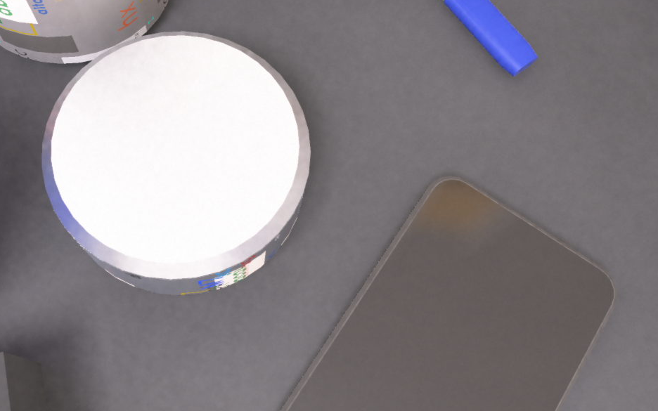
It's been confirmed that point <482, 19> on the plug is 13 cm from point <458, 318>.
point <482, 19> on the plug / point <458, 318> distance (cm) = 13
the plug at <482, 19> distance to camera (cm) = 30.3
